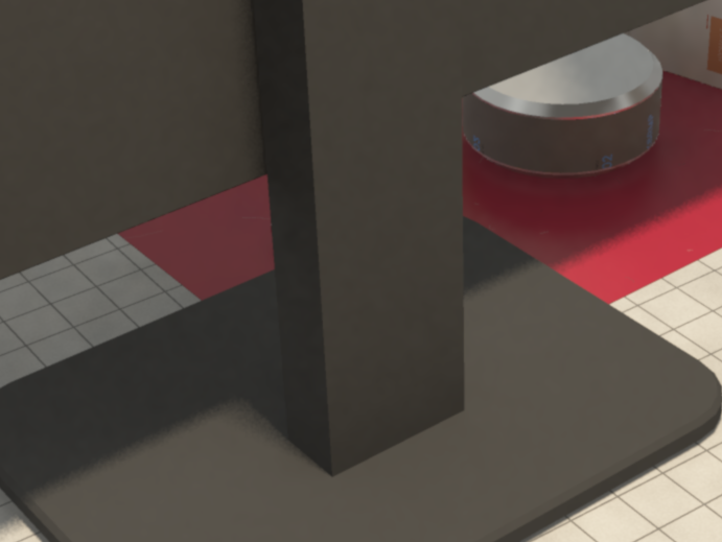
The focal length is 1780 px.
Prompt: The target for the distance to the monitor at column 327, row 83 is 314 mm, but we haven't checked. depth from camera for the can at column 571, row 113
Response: 725 mm

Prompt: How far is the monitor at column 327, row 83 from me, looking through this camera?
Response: 499 mm

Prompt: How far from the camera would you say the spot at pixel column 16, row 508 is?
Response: 582 mm

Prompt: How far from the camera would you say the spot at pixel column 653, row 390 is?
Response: 604 mm

